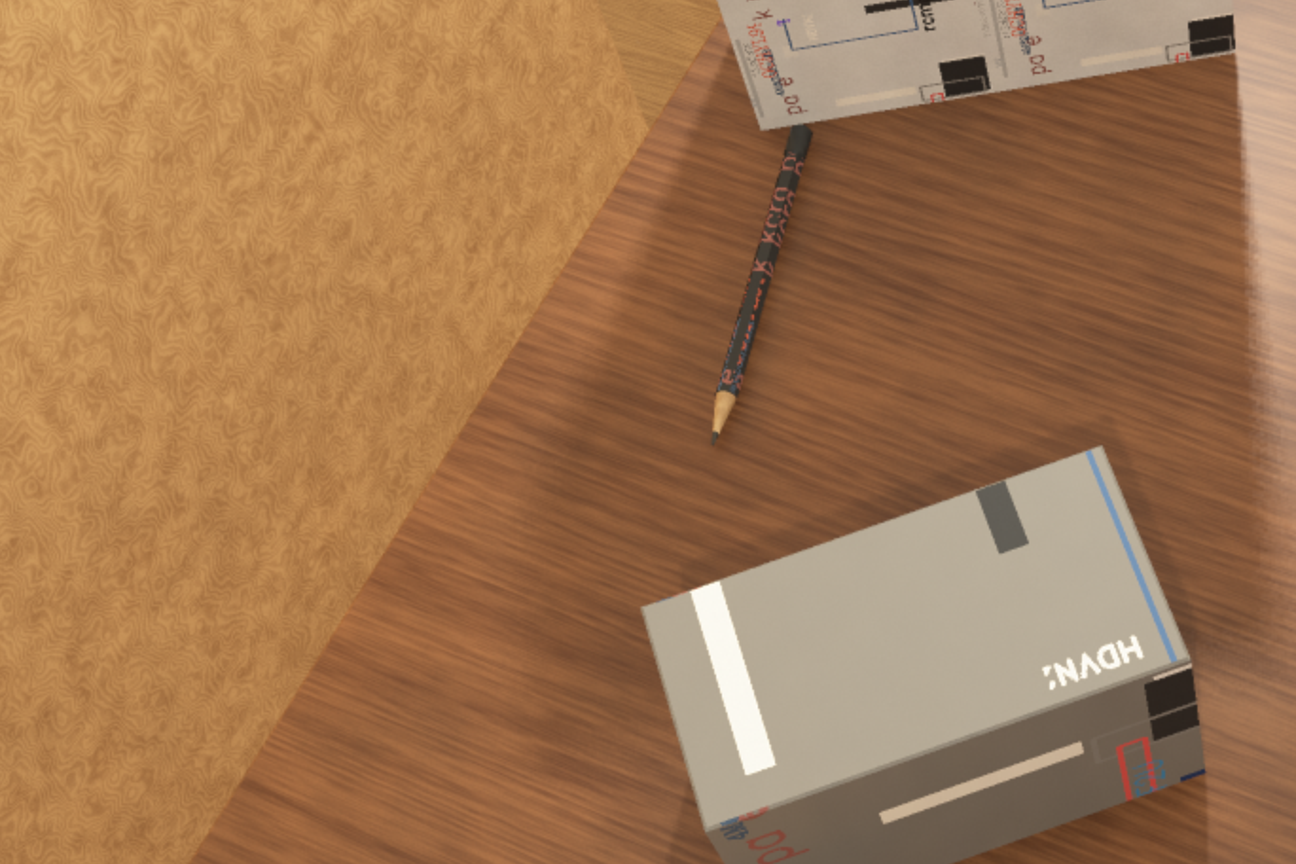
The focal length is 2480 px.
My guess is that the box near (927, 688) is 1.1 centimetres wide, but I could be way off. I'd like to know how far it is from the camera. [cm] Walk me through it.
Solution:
Physical size ≈ 12.8 cm
Endpoints: (688, 773), (1167, 604)
Size in the image = √((1167 − 688)² + (773 − 604)²) = 508 px
Depth = focal length × physical size / size in the image = 2480 × 12.8 / 508 = 62.5 cm
